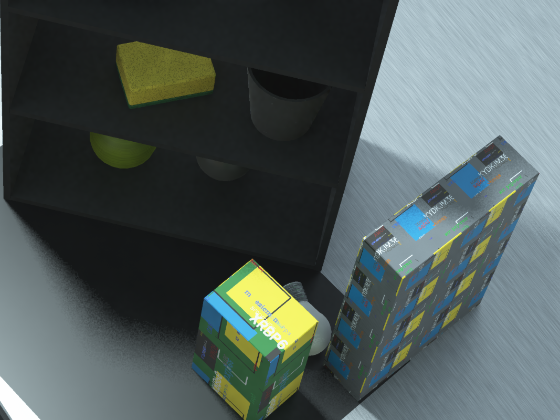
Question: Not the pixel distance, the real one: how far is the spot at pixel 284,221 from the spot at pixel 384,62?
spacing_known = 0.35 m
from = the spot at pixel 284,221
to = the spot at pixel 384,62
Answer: 0.35 m

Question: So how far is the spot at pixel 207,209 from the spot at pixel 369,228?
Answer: ~0.25 m

